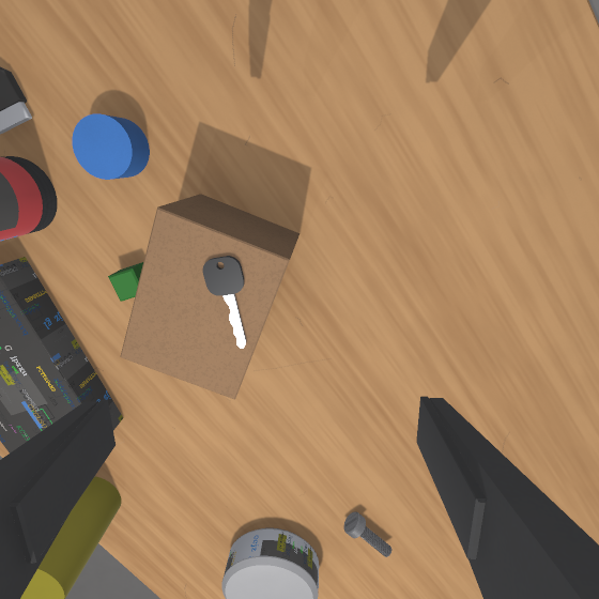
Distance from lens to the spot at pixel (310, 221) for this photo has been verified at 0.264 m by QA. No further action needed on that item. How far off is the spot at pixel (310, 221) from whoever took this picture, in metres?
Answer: 0.264 m
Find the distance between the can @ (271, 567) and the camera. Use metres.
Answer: around 0.33 m
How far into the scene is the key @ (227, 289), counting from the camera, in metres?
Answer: around 0.205 m
